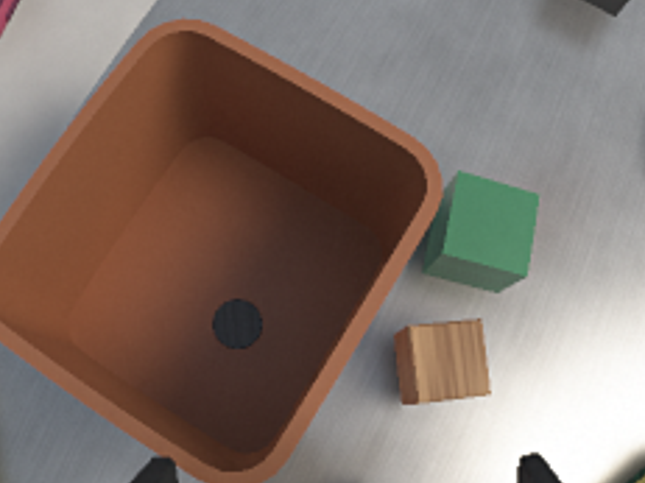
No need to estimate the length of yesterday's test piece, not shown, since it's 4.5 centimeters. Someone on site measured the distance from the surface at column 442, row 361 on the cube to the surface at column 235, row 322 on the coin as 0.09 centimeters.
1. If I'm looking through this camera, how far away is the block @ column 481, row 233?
21.9 centimeters.
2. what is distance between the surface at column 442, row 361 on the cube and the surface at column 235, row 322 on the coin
It looks closer to 7.6 centimeters, so I'd double-check that 0.09 centimeters.
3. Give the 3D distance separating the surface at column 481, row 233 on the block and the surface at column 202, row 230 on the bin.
10.4 centimeters.
